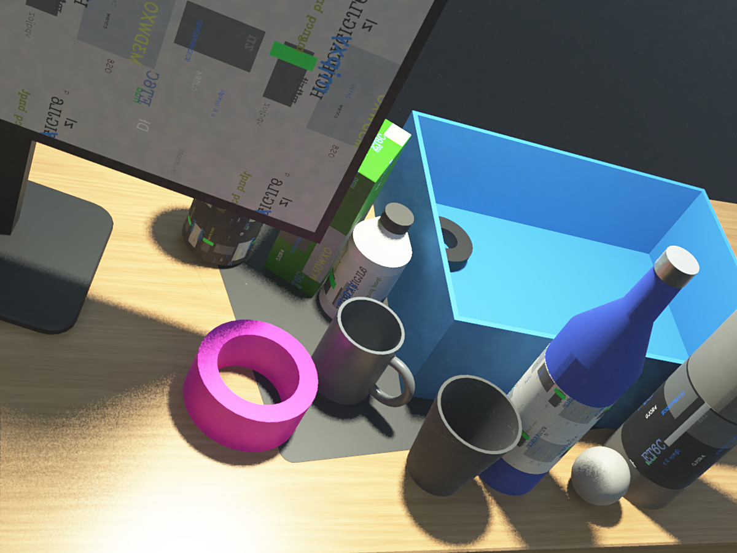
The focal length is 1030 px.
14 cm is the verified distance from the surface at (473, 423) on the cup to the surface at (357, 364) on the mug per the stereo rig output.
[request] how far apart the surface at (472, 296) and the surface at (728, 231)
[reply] 57.9 cm
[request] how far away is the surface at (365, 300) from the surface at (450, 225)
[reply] 28.5 cm
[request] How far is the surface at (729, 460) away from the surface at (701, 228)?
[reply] 32 cm
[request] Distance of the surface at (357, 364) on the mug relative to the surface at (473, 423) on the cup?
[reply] 14 cm
